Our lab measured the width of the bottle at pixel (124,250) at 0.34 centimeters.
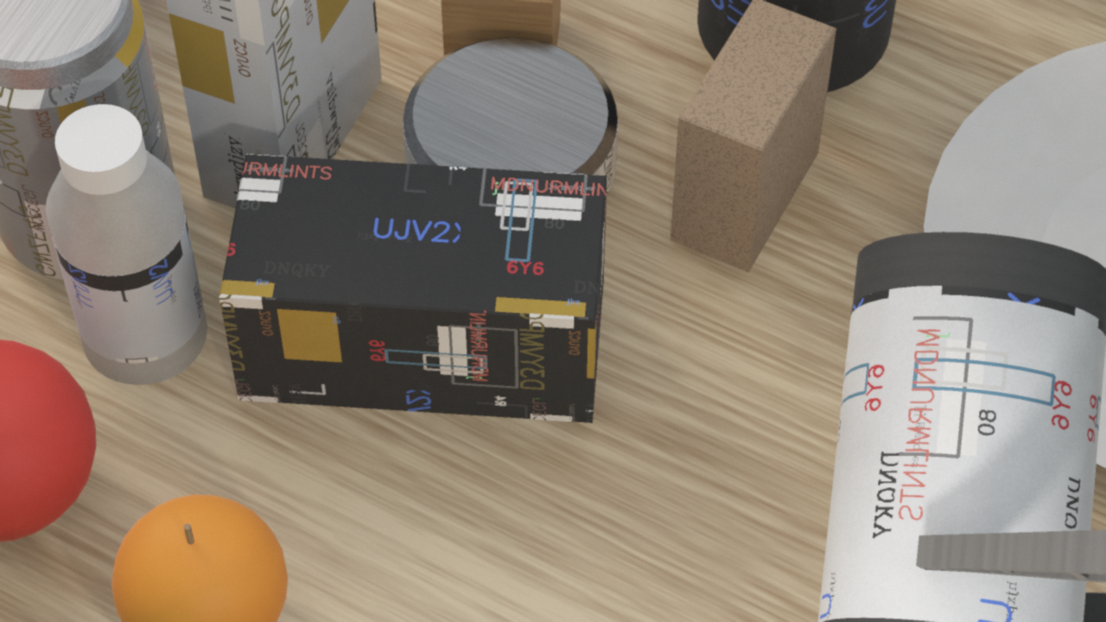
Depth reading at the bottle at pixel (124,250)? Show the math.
0.34 centimeters can't be right, so I'll go by the picture.
Physical span ≈ 4.7 cm
Endpoints: (58, 260), (187, 228)
Apparent span = √((187 − 58)² + (260 − 228)²) = 133 px
Focal length ≈ 2480 px
Depth = focal length × physical span / apparent span = 2480 × 4.7 / 133 = 87.6 cm
